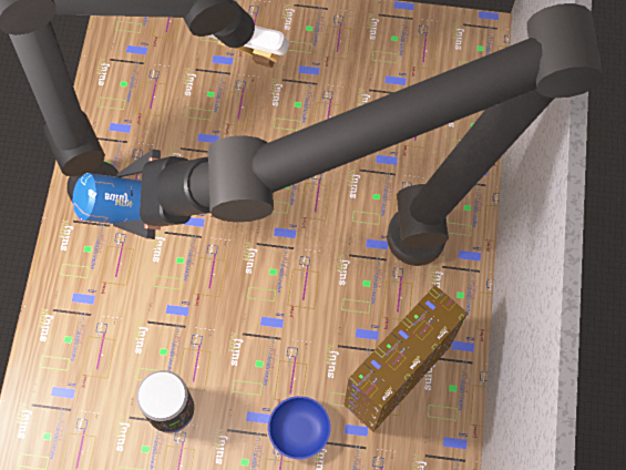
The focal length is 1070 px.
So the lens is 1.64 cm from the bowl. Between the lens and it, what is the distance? That 1.64 cm doesn't fit this picture. I'd estimate 1.64 m.
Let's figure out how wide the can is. I'd put it at 0.07 m.
